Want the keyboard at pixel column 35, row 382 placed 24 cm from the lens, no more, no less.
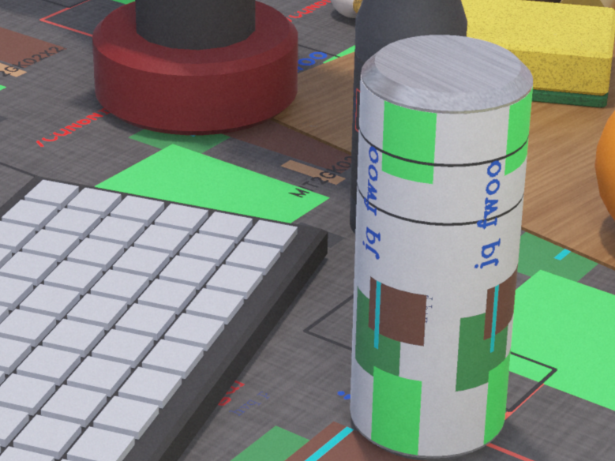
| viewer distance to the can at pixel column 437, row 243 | 54.4 cm |
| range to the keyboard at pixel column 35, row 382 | 59.6 cm |
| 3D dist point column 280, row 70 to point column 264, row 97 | 1.5 cm |
